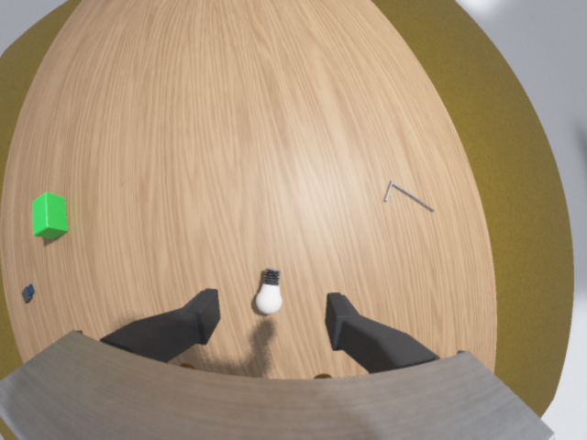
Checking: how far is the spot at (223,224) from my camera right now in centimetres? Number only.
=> 20.2
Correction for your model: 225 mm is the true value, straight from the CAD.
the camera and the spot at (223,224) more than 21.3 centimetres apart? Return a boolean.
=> True
